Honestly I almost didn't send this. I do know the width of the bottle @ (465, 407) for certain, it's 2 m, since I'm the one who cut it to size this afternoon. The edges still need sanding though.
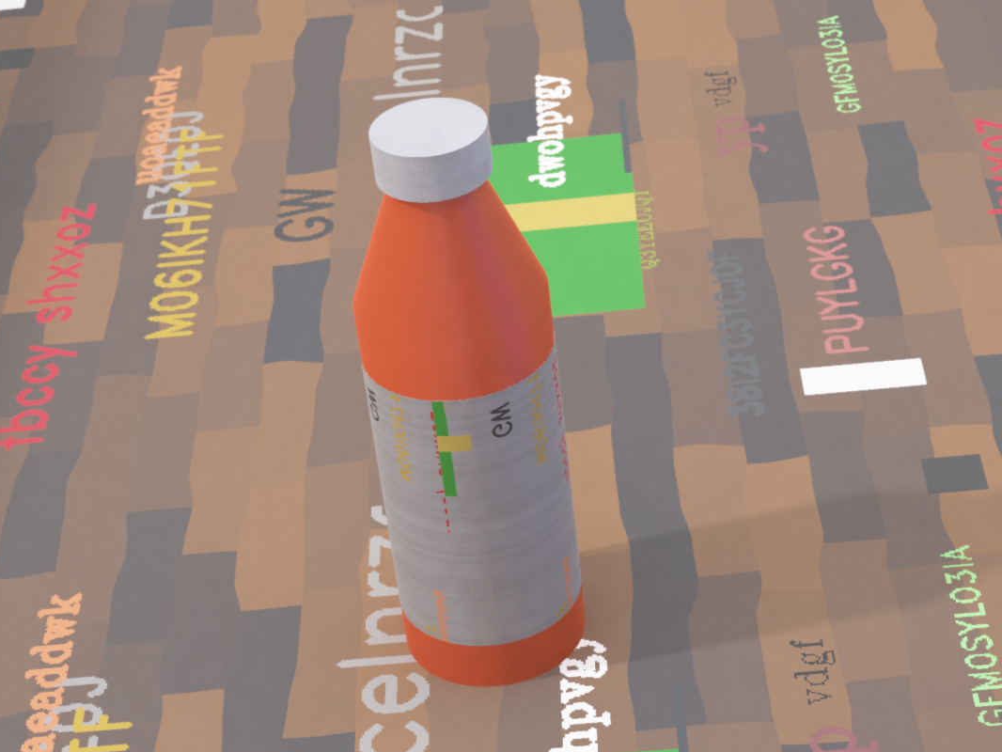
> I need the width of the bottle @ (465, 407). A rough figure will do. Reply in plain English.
That 2 m doesn't fit this picture. I'd estimate 2 inches.
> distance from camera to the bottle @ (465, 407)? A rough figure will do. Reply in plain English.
About 27 inches.
